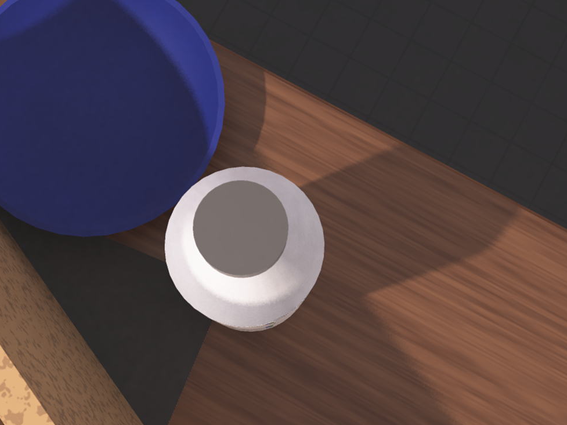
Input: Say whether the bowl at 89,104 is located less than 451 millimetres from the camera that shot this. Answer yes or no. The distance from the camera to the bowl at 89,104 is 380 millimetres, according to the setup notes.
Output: yes
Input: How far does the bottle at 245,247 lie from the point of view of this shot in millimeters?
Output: 239
